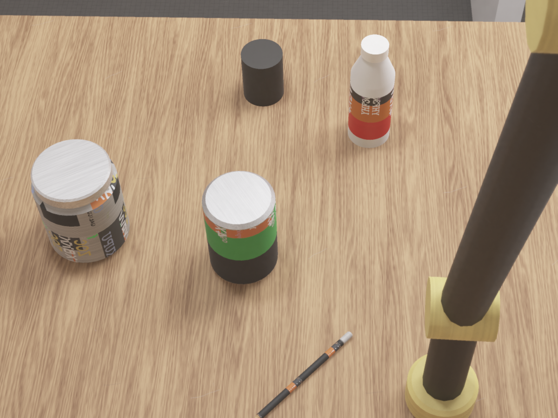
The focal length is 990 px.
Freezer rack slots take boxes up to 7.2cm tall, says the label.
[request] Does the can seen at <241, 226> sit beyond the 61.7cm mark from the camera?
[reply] yes
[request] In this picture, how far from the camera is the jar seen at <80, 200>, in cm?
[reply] 98.7cm
